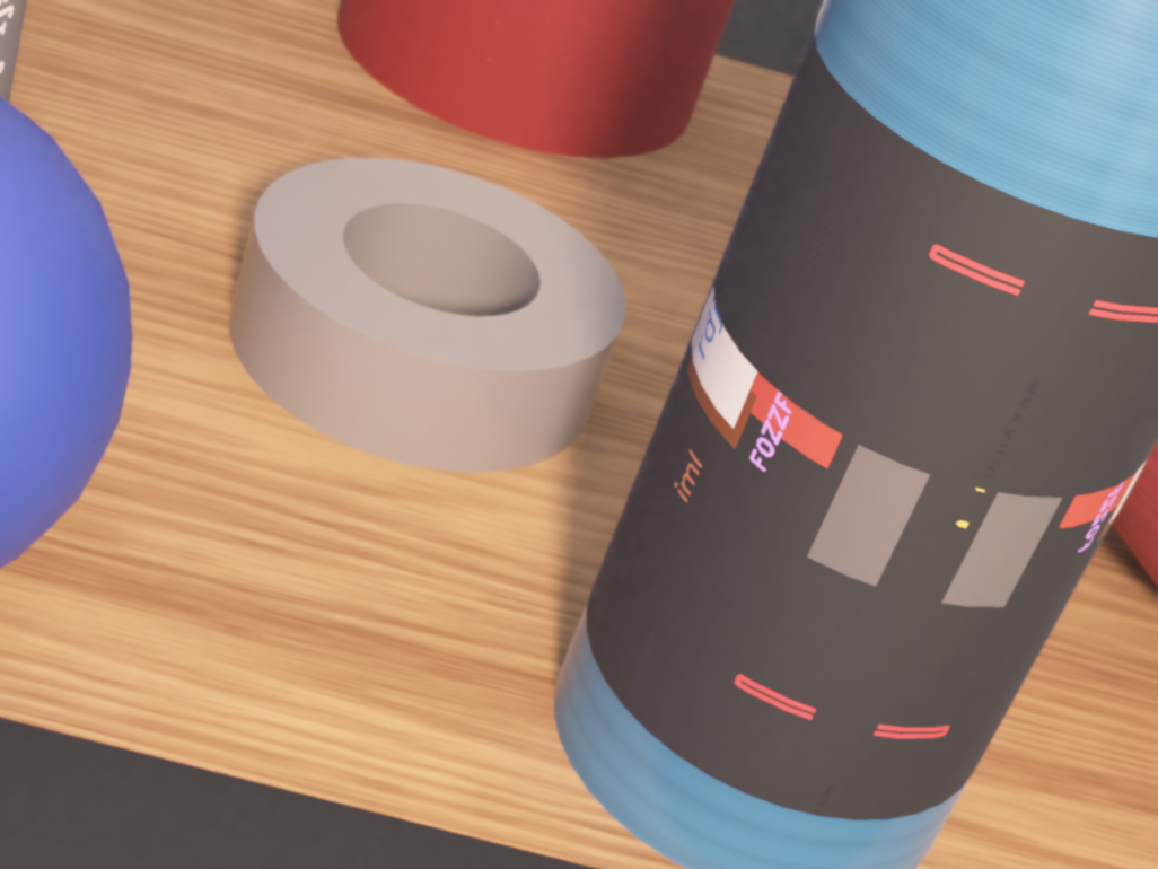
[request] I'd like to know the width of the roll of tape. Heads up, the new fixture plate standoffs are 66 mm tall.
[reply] 58 mm.
